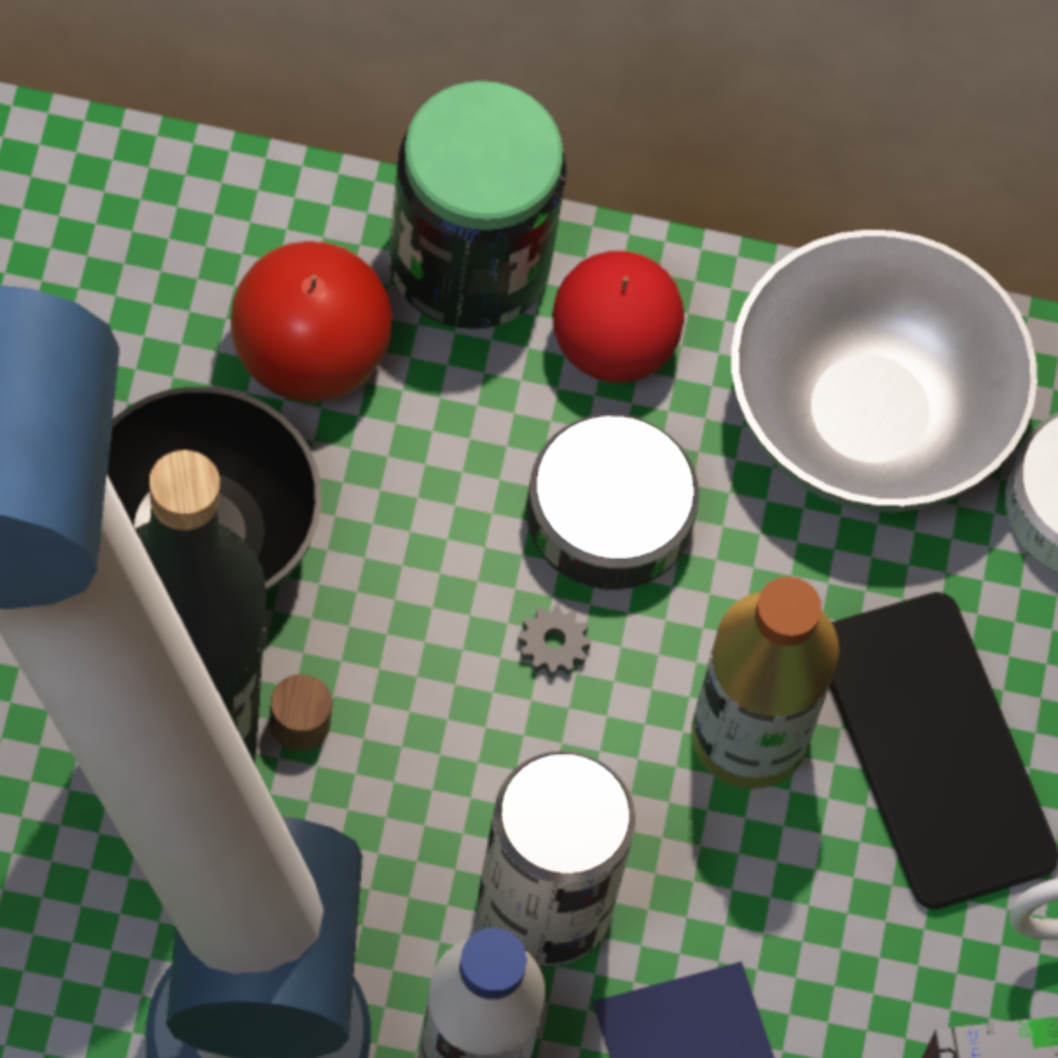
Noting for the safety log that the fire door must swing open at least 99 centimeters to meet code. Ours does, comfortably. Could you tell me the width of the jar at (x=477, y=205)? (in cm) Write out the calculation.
Depth ≈ 232.0 cm
Edges: (395, 196), (558, 213)
Apparent size = √((558 - 395)² + (213 - 196)²) = 164 px
Focal length ≈ 4690 px
Real size = depth × apparent size / focal length = 232.0 × 164 / 4690 = 8.1 cm
